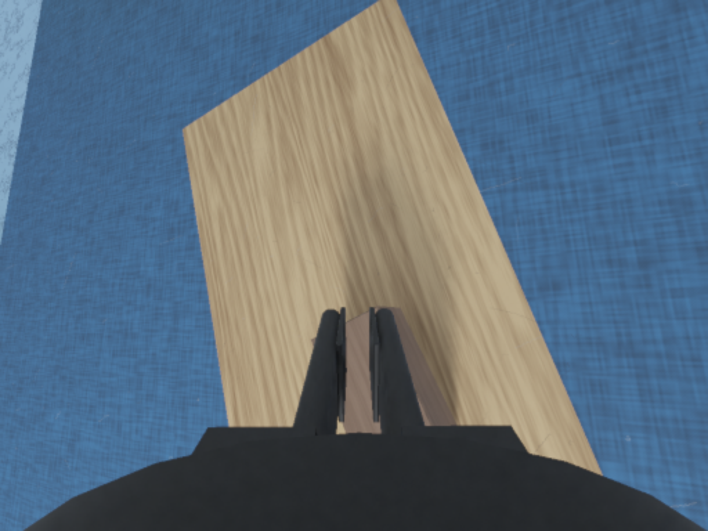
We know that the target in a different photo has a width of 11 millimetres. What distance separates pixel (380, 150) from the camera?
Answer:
278 millimetres
